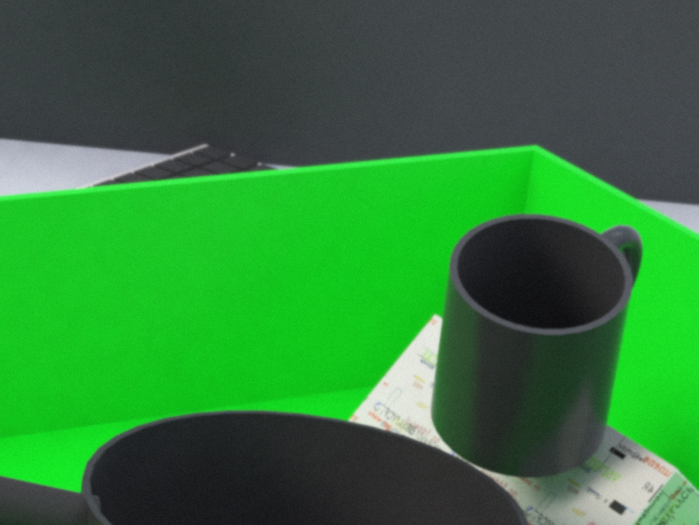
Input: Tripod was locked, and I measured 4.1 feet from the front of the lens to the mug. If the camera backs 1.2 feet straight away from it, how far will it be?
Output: 5.3 feet
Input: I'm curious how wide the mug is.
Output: 0.2 feet
